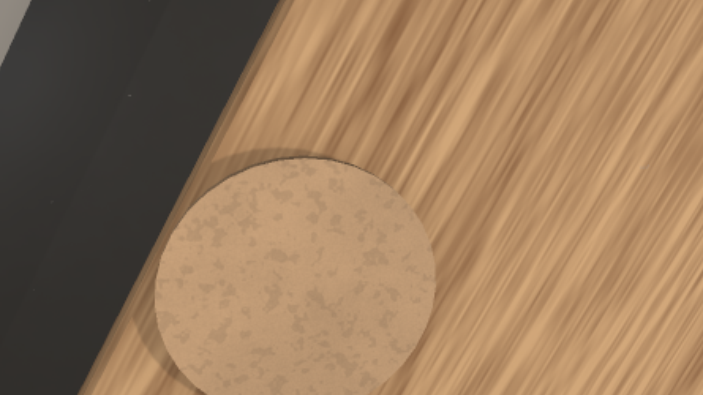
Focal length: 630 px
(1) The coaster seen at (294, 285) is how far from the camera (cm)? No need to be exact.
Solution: approximately 20 cm
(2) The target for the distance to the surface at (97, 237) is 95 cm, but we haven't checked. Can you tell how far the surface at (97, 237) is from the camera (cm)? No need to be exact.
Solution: approximately 97 cm
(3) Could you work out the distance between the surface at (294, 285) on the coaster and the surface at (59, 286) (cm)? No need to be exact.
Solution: approximately 89 cm
